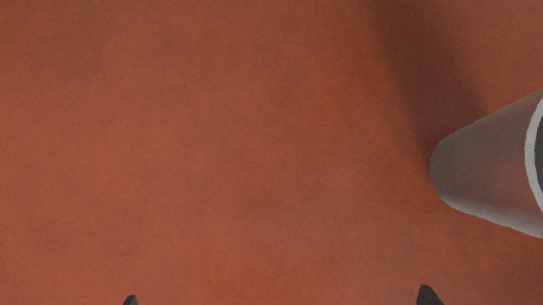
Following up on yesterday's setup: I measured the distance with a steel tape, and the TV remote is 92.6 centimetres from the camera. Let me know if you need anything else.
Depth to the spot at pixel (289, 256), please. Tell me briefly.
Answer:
Around 19.5 centimetres.
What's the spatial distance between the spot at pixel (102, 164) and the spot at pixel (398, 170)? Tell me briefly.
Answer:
About 16.7 centimetres apart.
